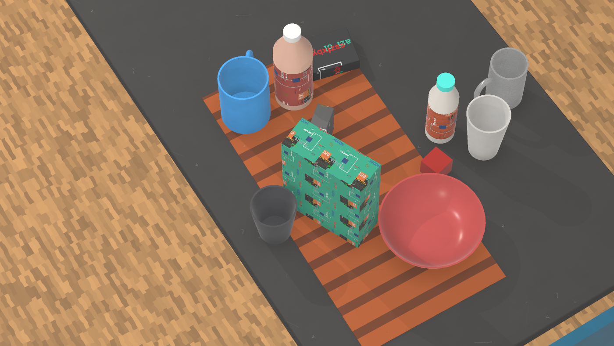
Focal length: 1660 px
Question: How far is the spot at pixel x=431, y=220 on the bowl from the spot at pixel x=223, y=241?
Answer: About 1.03 meters

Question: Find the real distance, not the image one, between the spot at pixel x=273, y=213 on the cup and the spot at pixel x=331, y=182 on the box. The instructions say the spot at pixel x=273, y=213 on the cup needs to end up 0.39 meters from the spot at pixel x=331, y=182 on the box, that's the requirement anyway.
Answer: About 0.19 meters

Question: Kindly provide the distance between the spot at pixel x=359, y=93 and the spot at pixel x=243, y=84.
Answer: About 0.21 meters

